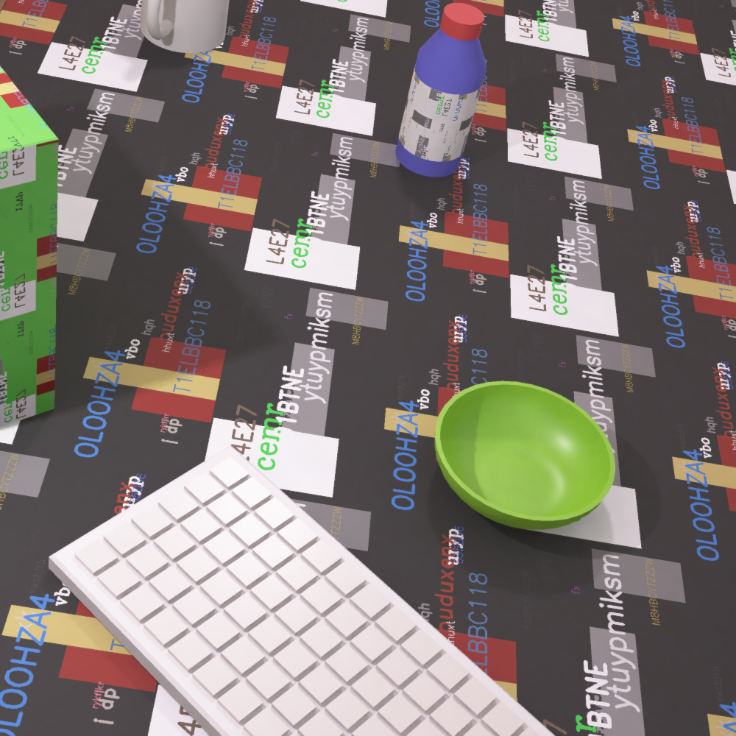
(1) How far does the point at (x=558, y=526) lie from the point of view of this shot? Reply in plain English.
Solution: Roughly 0.762 metres.
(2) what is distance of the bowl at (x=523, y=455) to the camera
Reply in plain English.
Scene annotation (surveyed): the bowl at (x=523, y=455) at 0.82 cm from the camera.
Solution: About 0.824 metres, going by the photo. Is 0.82 cm a typo?
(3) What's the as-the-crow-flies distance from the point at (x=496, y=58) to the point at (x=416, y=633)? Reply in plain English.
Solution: About 0.633 metres.
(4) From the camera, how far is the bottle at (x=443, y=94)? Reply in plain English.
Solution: It's roughly 0.972 metres from the lens.
